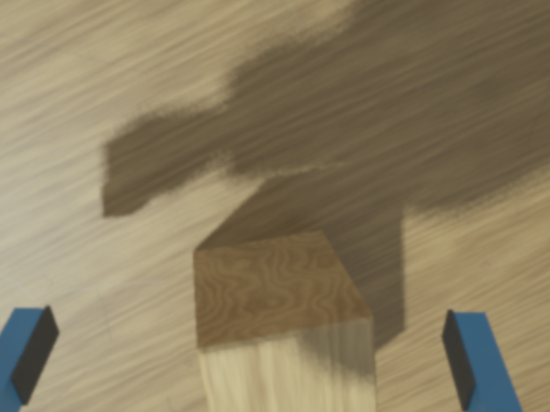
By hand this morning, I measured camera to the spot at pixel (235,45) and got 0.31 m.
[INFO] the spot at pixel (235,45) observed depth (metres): 0.31
